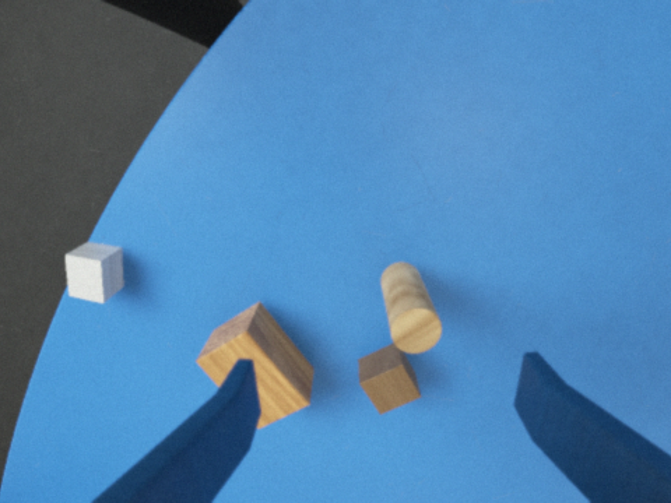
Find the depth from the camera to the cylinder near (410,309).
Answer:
Approximately 17.5 centimetres
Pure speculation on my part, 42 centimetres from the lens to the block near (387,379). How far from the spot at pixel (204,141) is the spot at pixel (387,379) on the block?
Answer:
Approximately 16.4 centimetres
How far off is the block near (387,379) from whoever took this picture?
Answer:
Approximately 22.5 centimetres
